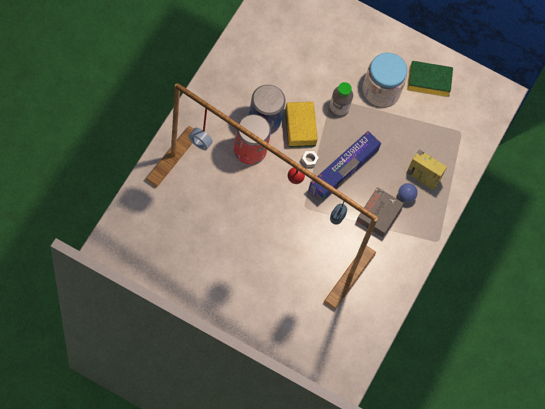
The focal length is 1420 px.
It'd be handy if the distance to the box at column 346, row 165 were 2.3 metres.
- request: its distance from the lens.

3.1 metres

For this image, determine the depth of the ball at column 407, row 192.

3.09 metres

